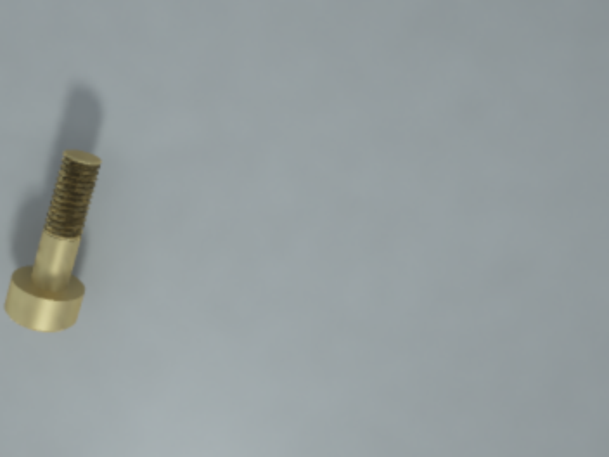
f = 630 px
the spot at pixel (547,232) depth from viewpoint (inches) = 12
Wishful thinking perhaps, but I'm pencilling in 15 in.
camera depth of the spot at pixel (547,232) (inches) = 12
